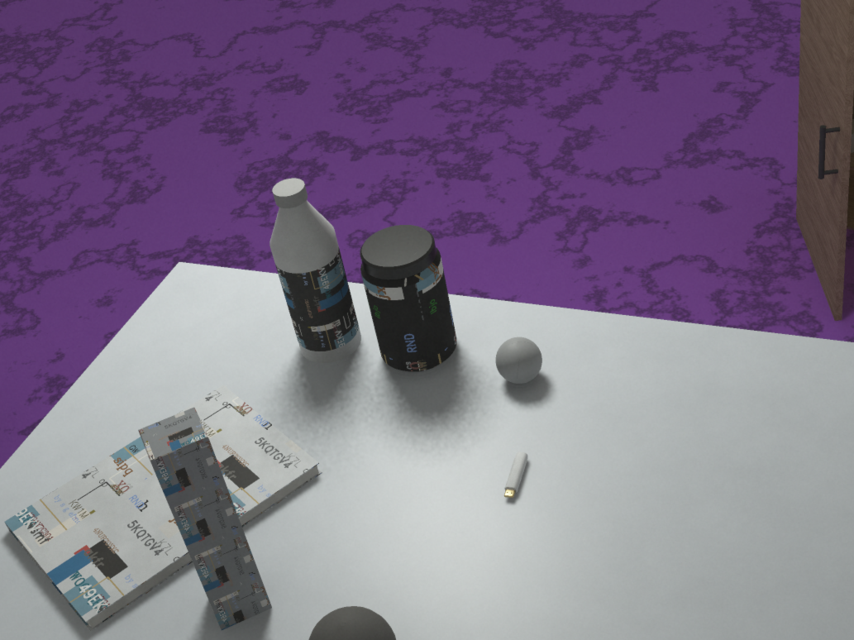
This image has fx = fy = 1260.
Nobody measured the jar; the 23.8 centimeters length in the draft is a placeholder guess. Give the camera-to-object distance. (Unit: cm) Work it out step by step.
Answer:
Physical size ≈ 13.9 cm
Edge pixels: (391, 227), (426, 370)
Size in the image = sqrt((426 - 391)^2 + (370 - 227)^2) = 147 px
Distance from the camera = focal length * physical size / size in the image = 1260 * 13.9 / 147 = 119.1 cm
